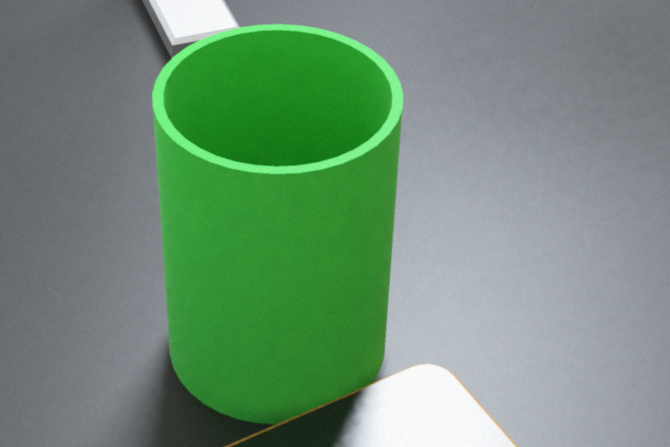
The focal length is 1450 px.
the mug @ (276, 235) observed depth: 40.3 cm
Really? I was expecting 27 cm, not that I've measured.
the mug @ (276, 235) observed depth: 40.3 cm
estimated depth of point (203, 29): 59.8 cm
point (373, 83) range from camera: 43.4 cm
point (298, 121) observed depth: 46.3 cm
